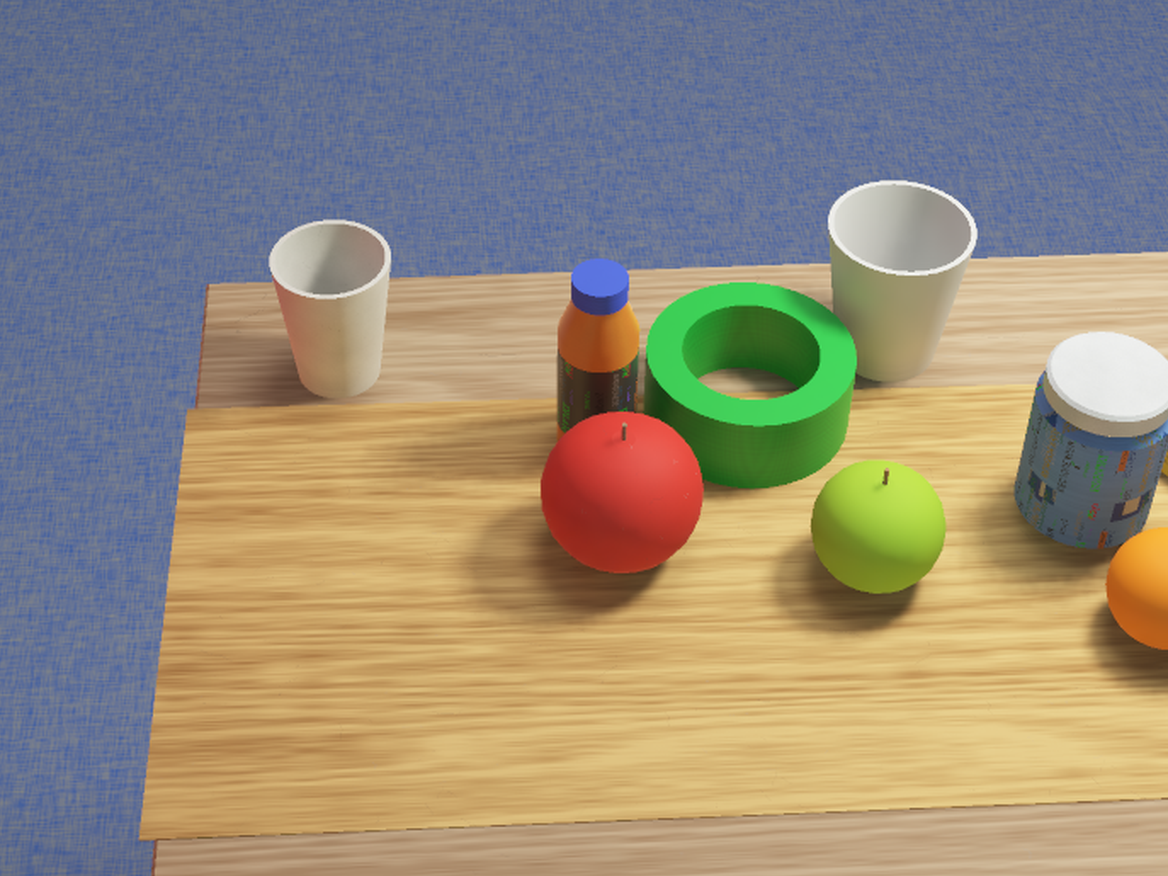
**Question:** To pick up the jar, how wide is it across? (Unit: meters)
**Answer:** 0.069 m.

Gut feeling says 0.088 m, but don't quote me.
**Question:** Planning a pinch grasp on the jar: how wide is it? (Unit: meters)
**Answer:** 0.069 m.

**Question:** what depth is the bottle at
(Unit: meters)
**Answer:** 1.11 m.

